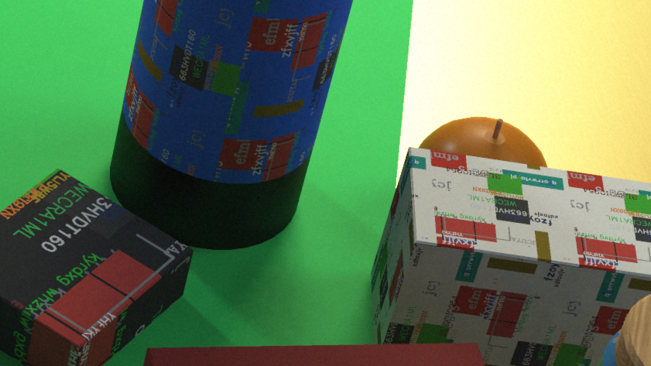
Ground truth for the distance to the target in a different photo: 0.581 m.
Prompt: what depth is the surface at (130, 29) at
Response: 1.239 m

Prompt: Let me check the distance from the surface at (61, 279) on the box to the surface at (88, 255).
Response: 0.02 m

